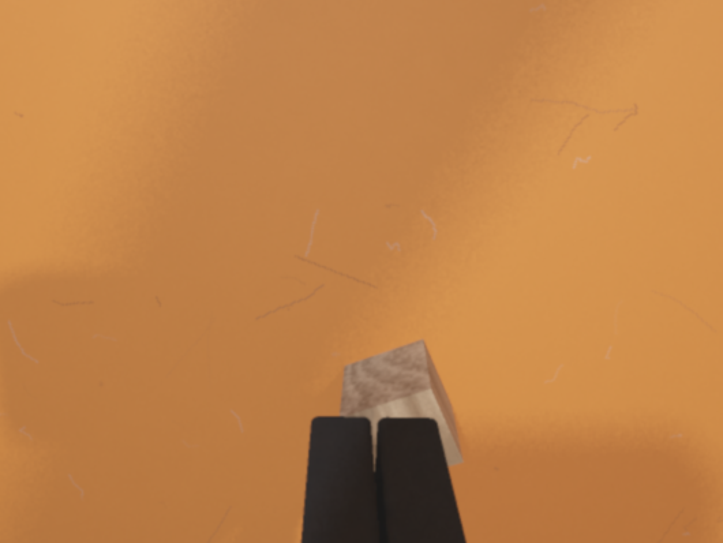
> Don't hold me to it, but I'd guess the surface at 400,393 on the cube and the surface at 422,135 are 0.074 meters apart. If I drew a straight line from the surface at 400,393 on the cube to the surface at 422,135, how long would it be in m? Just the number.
0.056
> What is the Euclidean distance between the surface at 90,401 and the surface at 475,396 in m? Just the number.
0.105
